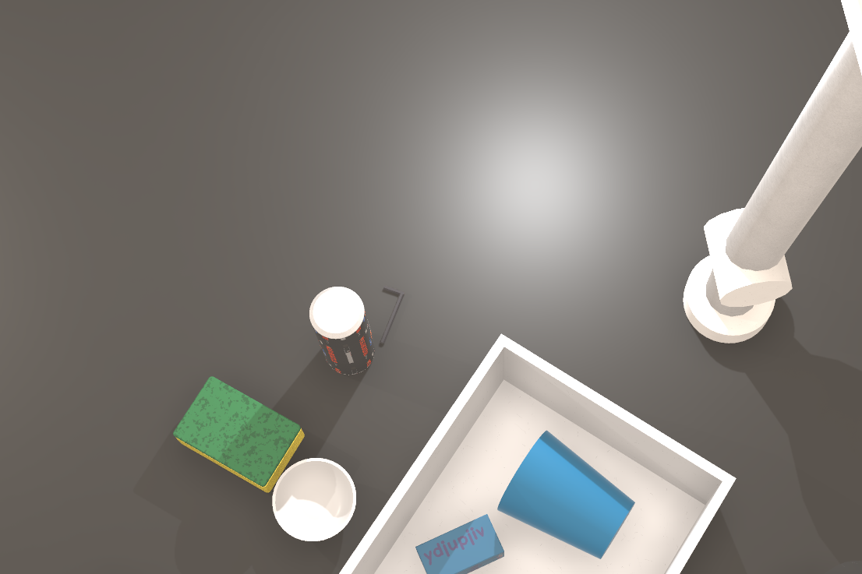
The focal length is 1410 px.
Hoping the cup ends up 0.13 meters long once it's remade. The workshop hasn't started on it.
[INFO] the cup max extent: 0.11 meters
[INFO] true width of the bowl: 0.08 meters
